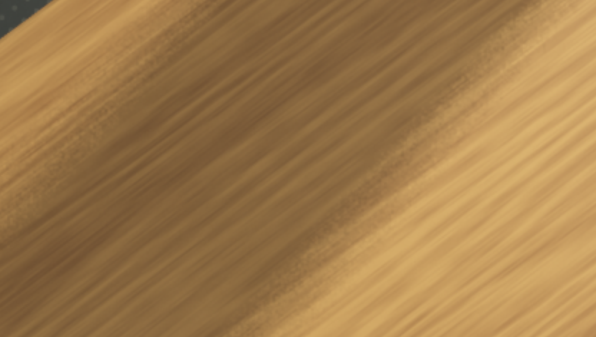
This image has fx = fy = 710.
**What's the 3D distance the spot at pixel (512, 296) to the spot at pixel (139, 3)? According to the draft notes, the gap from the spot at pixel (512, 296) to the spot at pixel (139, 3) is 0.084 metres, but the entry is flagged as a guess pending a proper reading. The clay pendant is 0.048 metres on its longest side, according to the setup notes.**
approximately 0.115 metres

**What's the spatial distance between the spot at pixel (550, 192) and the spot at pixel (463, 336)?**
approximately 0.04 metres

